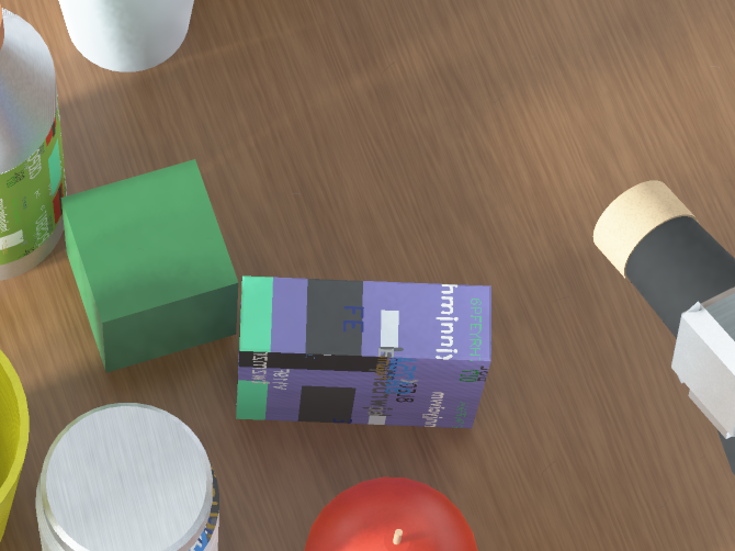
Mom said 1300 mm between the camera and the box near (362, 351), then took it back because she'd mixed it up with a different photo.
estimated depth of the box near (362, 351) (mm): 964
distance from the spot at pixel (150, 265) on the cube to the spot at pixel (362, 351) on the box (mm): 87
